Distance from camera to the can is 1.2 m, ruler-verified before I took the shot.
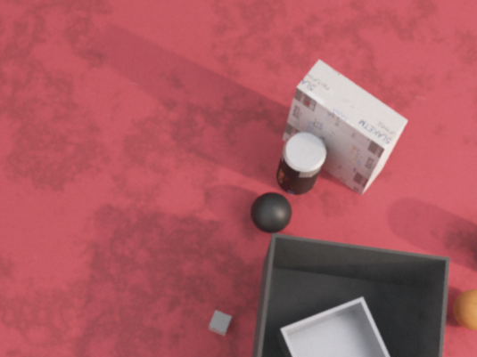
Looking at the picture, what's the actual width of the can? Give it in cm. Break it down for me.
Distance from the camera = 120.0 cm (as stated)
Endpoints: (280, 156), (319, 170)
Size in pixels = √((319 − 280)² + (170 − 156)²) = 41 px
Focal length ≈ 1120 px
Real size = distance from the camera × size in pixels / focal length = 120.0 × 41 / 1120 = 4.4 cm
